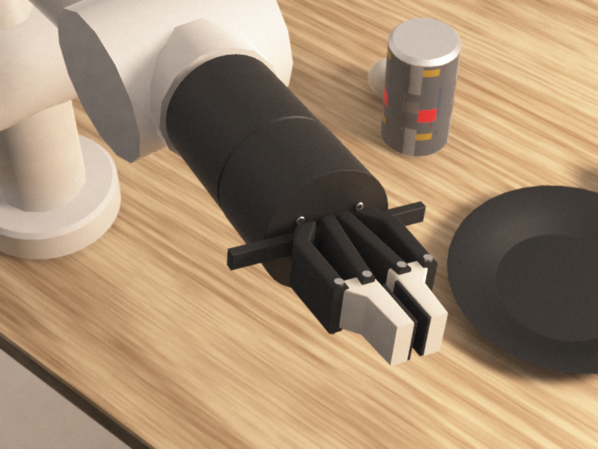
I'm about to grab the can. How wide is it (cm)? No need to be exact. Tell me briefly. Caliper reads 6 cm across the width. 6 cm
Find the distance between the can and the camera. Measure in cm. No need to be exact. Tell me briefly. Depth: 96 cm.
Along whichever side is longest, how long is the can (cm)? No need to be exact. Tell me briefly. 12 cm.
